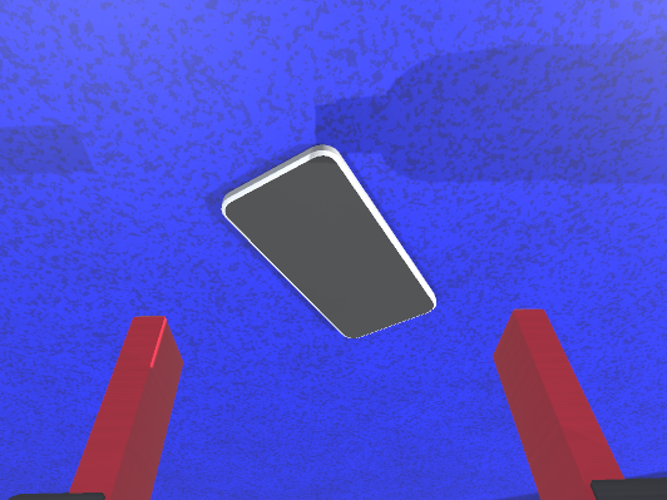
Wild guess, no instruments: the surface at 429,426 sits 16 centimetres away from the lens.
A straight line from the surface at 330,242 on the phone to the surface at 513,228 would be 11 centimetres long.
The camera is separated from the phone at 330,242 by 25 centimetres.
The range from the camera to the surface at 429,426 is 44 centimetres.
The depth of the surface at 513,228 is 26 centimetres.
